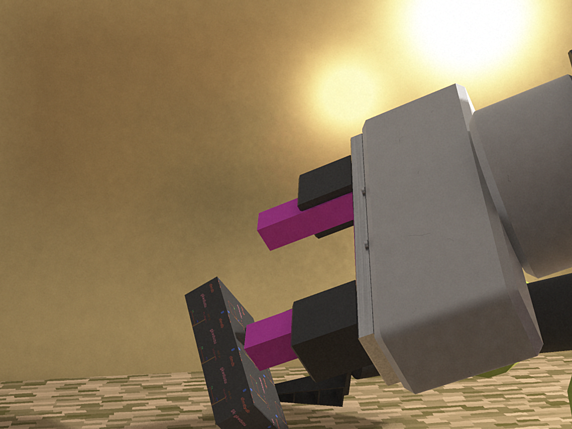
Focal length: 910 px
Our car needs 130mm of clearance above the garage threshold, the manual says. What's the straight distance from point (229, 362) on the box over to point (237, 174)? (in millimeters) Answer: Around 2810mm
